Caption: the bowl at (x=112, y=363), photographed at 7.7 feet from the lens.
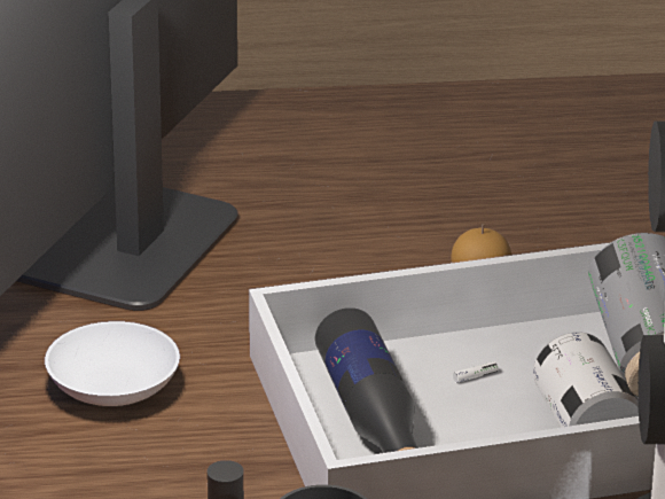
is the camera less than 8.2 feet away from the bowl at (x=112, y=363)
Yes.
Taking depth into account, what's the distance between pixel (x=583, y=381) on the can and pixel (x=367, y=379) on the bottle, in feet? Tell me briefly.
I get 0.6 feet.
